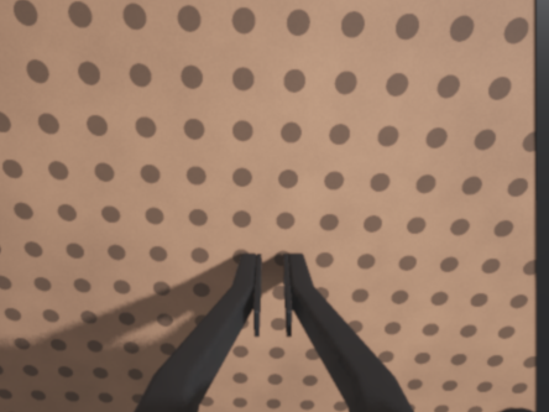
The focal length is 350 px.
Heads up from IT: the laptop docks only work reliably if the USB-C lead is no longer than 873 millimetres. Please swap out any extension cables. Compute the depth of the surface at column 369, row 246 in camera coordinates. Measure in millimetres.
151
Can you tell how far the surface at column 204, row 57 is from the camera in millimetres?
122
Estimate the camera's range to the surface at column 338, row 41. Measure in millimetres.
121
